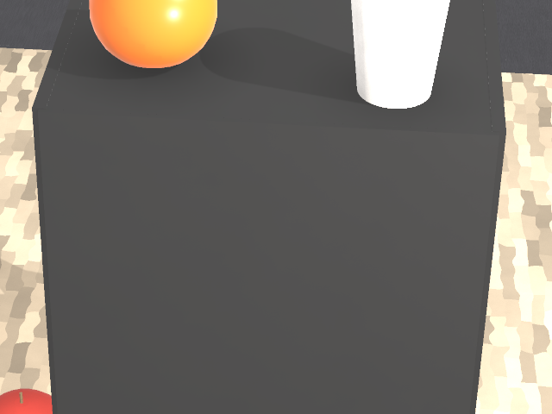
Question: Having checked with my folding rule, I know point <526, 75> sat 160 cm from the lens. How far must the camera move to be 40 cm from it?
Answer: 120 cm

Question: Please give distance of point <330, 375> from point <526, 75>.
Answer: 76.3 cm

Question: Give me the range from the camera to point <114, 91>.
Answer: 83.3 cm

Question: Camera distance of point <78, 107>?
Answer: 82 cm

